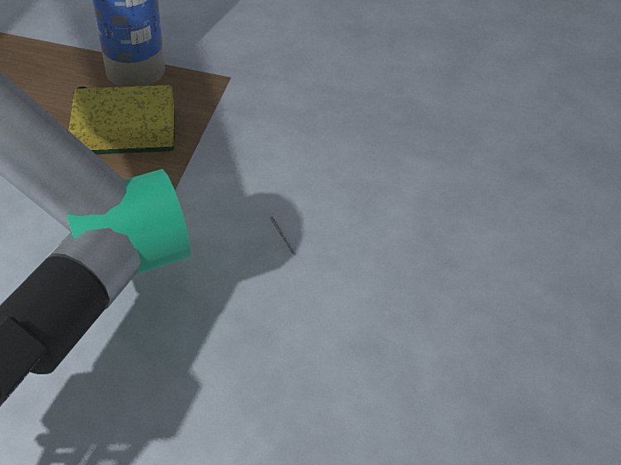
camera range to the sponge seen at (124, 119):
79 centimeters
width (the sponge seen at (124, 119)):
7.9 centimeters
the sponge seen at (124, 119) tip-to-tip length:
11.5 centimeters
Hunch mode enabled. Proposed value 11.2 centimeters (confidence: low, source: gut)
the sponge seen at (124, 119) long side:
11.5 centimeters
